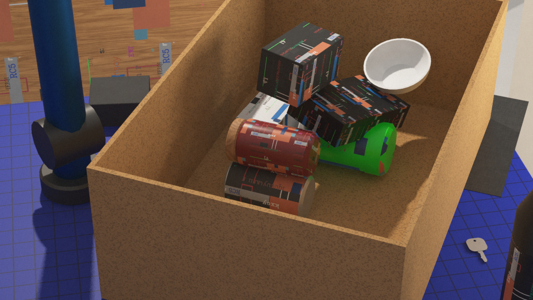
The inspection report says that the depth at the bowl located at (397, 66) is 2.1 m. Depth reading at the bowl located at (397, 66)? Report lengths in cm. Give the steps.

Depth = 210.0 cm, as given
So the depth is 210.0 cm.
